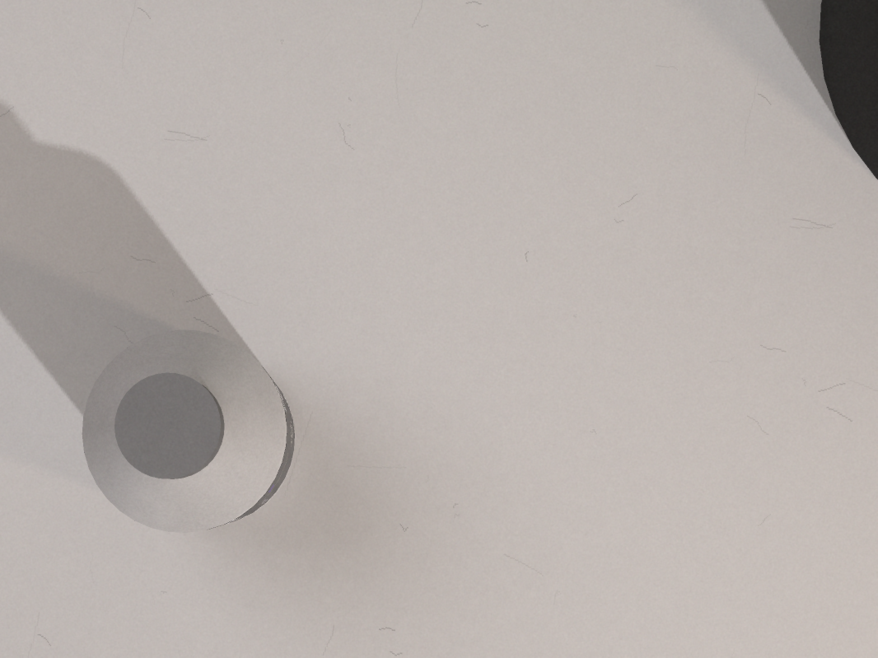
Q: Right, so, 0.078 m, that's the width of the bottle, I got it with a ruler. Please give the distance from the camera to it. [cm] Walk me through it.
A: Actual size = 7.8 cm, as given
Edge pixels: (104, 494), (267, 372)
Apparent size = sqrt((267 - 104)^2 + (494 - 372)^2) = 204 px
Focal length ≈ 1580 px
Distance = focal length * actual size / apparent size = 1580 * 7.8 / 204 = 60.4 cm
